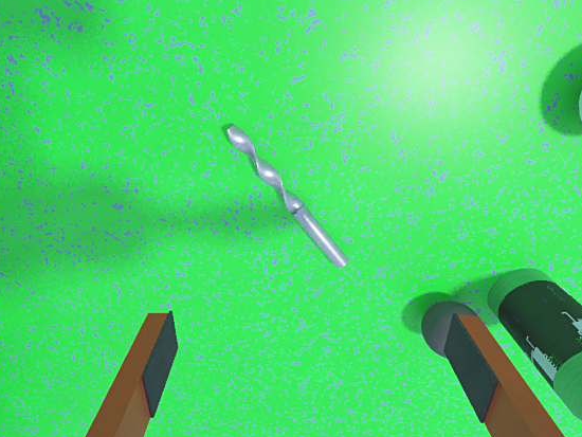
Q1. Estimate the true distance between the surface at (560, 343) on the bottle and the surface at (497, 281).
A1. The Euclidean distance from the surface at (560, 343) on the bottle to the surface at (497, 281) measures 2.4 inches.

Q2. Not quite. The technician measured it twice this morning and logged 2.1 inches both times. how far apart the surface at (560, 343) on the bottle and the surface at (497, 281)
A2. Straight-line distance, the surface at (560, 343) on the bottle to the surface at (497, 281): 2.1 inches.

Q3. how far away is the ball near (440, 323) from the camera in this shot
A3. The distance from the camera to the ball near (440, 323) is 8.5 inches.

